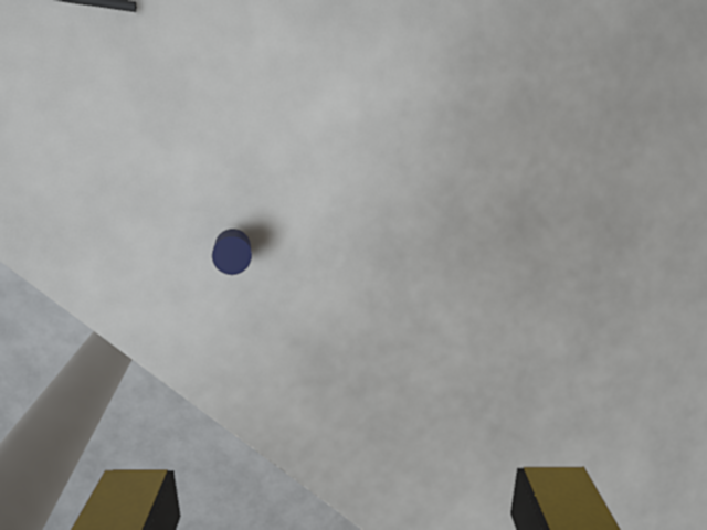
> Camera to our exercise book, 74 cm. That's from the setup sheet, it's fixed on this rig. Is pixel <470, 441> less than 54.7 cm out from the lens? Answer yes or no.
yes
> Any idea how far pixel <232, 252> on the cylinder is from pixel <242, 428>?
about 15.5 cm
